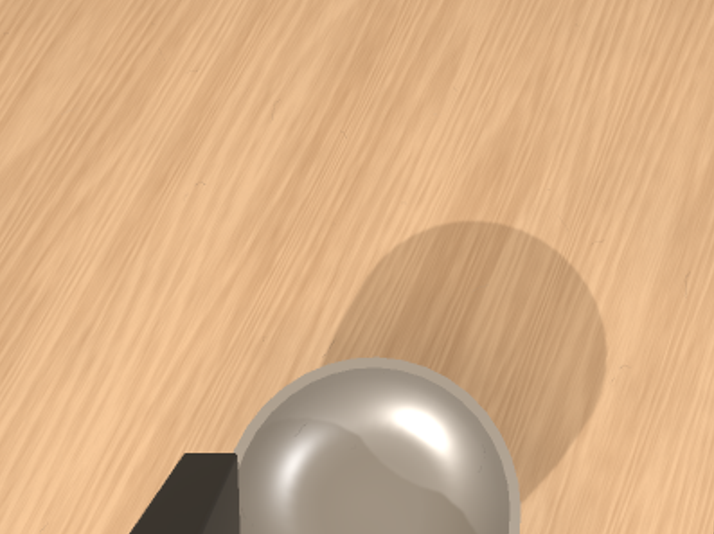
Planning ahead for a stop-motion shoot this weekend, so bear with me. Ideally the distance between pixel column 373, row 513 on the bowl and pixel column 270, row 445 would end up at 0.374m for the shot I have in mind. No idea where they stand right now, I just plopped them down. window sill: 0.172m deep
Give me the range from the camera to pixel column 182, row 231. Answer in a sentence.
Pixel column 182, row 231 is at a depth of 0.293m.
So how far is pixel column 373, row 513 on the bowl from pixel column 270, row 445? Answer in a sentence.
The 3D distance between pixel column 373, row 513 on the bowl and pixel column 270, row 445 comes to 0.037m.
